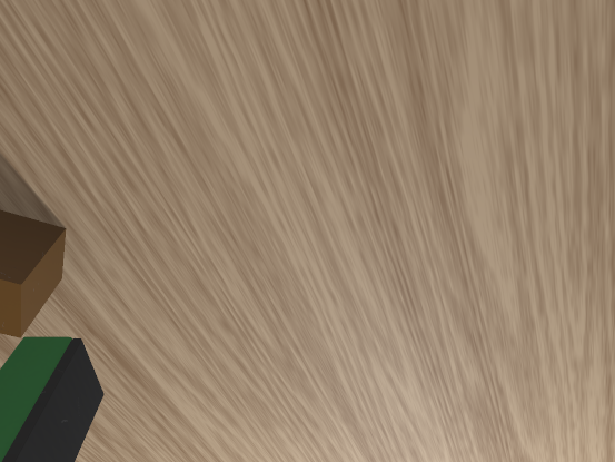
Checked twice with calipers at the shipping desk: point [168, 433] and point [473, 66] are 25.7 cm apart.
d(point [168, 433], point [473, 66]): 25.7 cm
